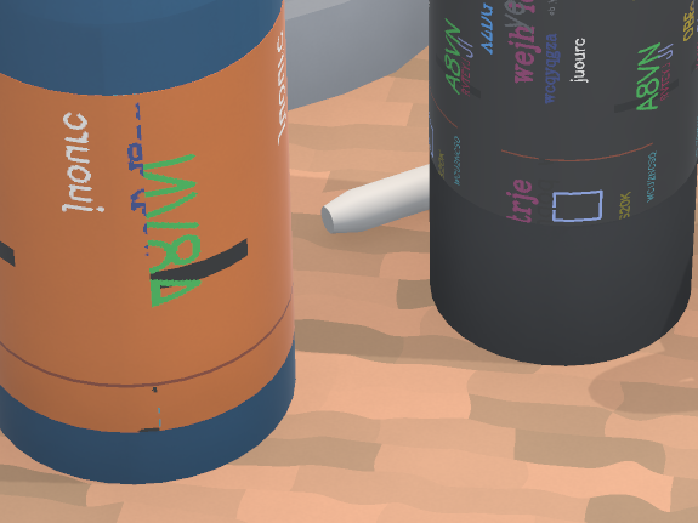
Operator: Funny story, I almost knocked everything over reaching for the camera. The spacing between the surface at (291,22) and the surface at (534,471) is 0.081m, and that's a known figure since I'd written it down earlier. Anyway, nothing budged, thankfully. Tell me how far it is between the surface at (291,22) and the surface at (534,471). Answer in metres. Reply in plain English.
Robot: The 3D distance between the surface at (291,22) and the surface at (534,471) comes to 0.081 metres.
